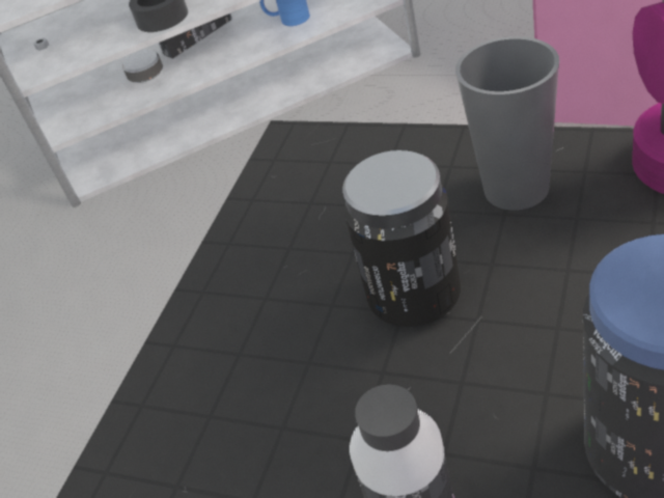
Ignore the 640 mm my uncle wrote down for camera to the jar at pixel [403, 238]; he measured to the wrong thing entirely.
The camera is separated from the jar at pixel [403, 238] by 517 mm.
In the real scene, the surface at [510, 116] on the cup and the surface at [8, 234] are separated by 1534 mm, point to point.
